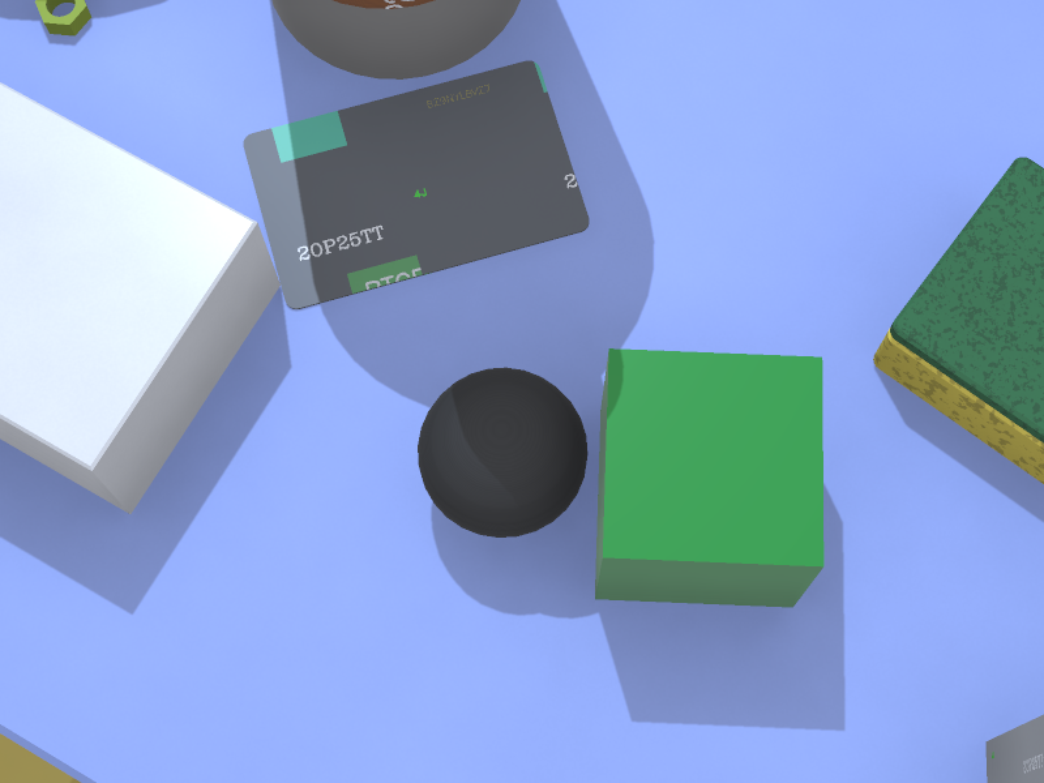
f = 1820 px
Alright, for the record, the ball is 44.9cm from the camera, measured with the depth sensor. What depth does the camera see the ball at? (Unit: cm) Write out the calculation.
Depth ≈ 44.9 cm (as stated)
No estimate is needed, so the answer is 44.9 cm.
